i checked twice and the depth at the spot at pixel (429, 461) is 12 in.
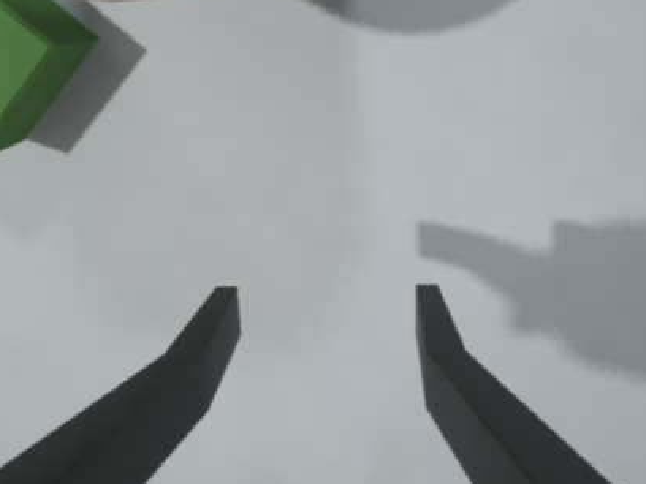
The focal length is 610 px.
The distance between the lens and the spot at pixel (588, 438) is 12 in.
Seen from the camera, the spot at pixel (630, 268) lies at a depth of 10 in.
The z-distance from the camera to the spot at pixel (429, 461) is 12 in.
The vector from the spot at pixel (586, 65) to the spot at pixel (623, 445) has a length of 7 in.
